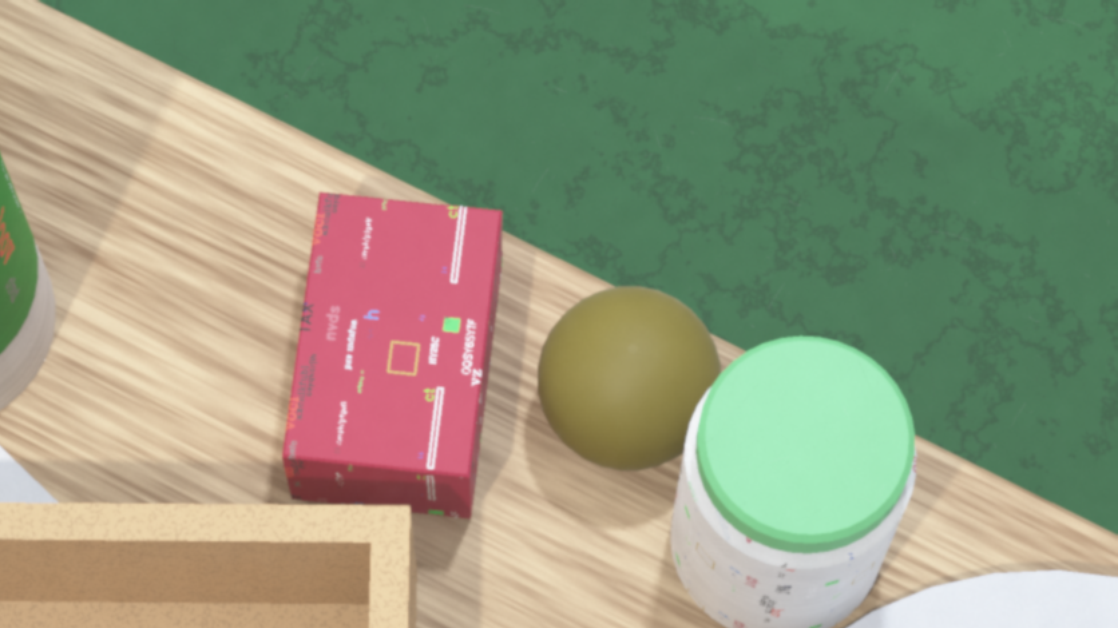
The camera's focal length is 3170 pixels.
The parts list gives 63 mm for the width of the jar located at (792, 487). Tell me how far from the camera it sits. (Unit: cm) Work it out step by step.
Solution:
Actual size = 6.3 cm, as given
Endpoints: (687, 443), (893, 532)
Size in pixels = sqrt((893 - 687)^2 + (532 - 443)^2) = 224 px
Depth = focal length * actual size / size in pixels = 3170 * 6.3 / 224 = 89.2 cm
